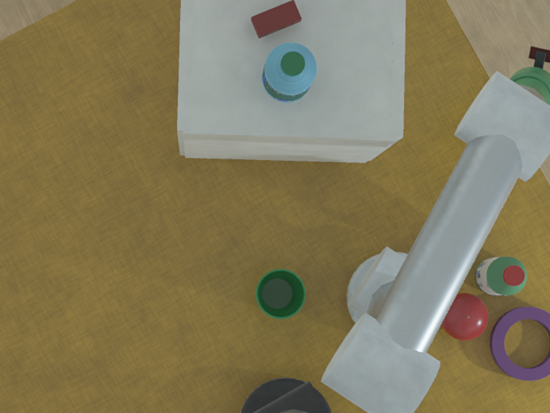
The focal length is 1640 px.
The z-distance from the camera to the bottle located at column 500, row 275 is 7.9ft.
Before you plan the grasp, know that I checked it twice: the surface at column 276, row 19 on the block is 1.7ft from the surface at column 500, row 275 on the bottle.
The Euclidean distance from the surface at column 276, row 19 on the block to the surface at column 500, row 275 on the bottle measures 1.7ft.
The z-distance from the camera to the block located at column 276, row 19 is 6.6ft.
